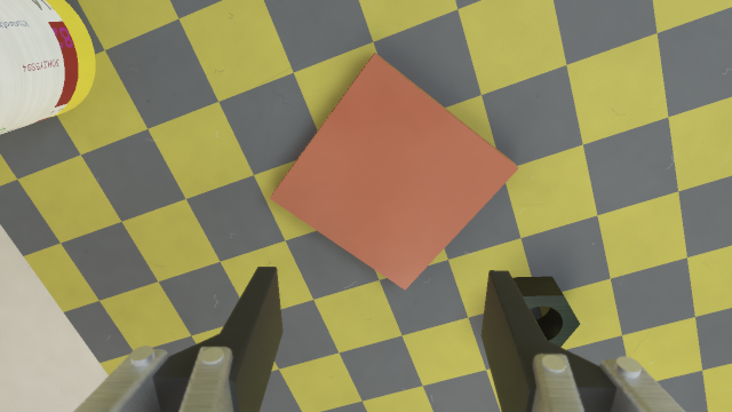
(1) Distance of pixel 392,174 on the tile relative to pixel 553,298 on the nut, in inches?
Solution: 4.4
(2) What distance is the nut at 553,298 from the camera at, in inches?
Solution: 10.4
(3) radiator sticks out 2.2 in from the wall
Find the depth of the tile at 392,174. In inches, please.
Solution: 9.9
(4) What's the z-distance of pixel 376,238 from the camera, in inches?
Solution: 10.5
